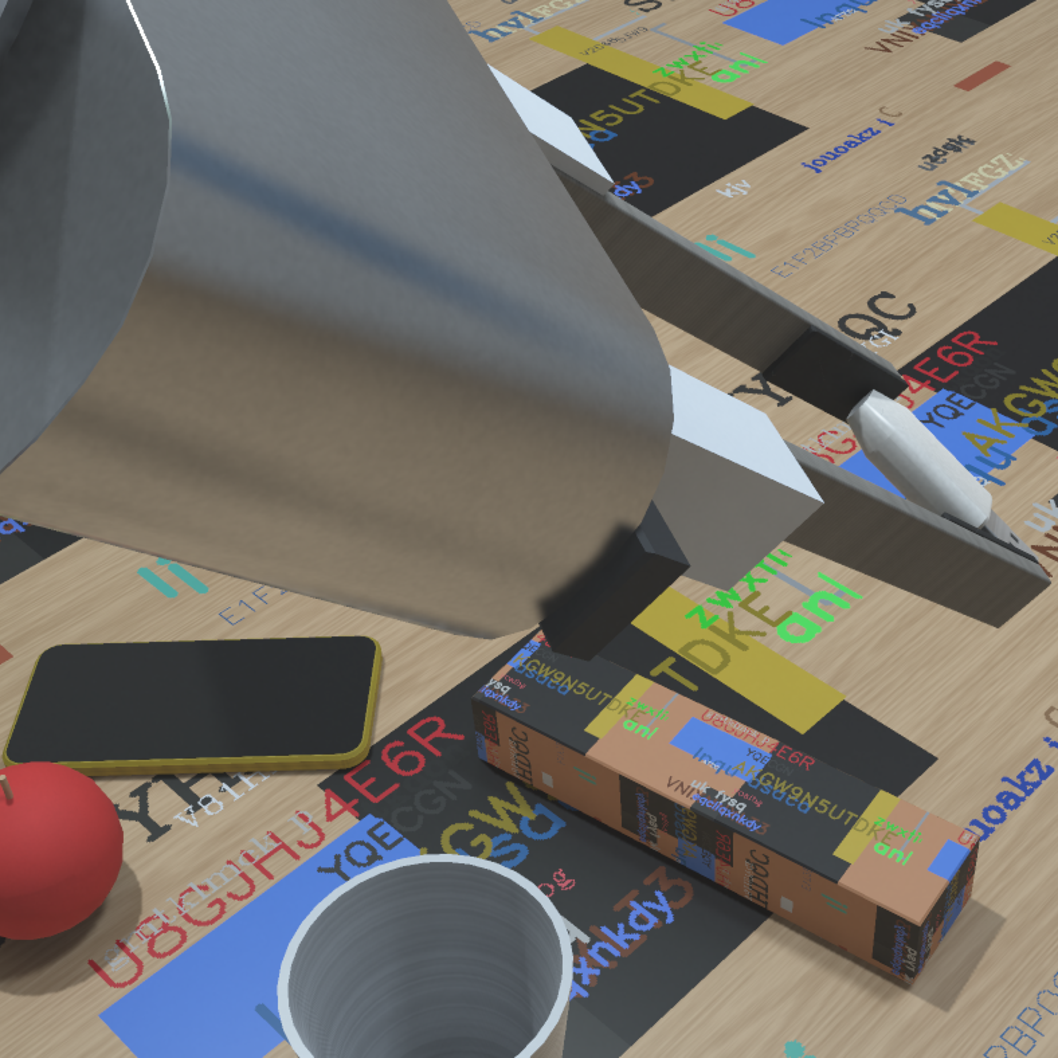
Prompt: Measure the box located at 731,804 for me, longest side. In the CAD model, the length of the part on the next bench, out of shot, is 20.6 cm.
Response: approx. 19.6 cm

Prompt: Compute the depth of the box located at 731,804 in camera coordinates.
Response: approx. 61.1 cm

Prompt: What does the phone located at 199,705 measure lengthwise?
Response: approx. 14.5 cm

